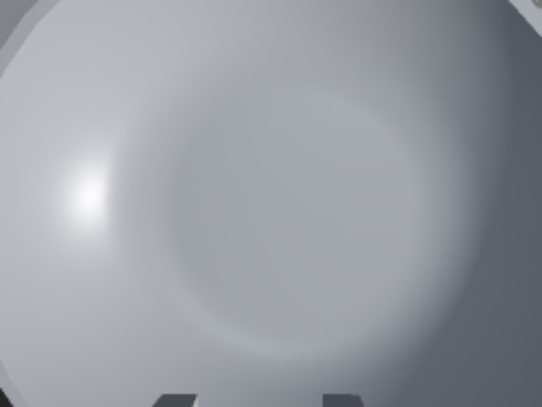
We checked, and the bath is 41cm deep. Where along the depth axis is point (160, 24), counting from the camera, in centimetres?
approximately 19.1 centimeters

